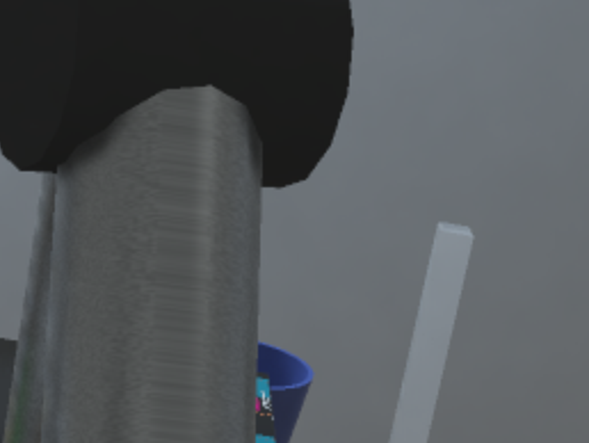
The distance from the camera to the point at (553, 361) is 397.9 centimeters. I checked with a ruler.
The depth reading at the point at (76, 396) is 54.7 centimeters.
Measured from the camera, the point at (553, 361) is 397.9 centimeters away.
